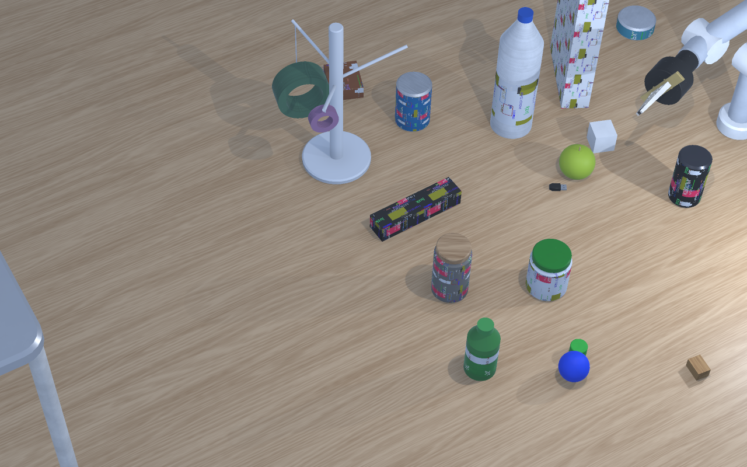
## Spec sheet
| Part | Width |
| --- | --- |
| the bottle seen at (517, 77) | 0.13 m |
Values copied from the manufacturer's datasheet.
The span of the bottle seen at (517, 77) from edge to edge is 0.13 m.
